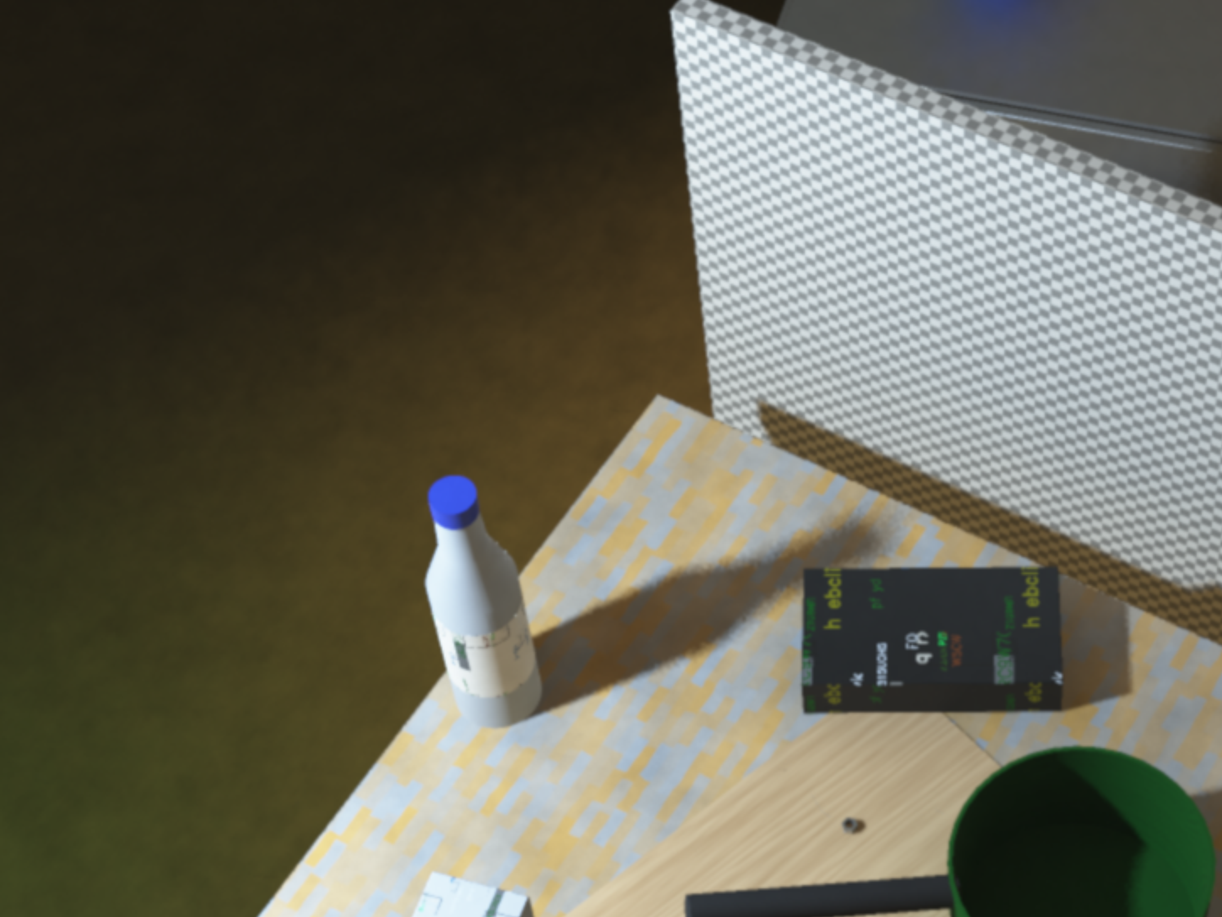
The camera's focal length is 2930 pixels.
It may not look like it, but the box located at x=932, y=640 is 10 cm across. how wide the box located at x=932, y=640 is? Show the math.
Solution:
Physical size ≈ 10.0 cm (your figure)
No estimate is needed, so the answer is 10.0 cm.
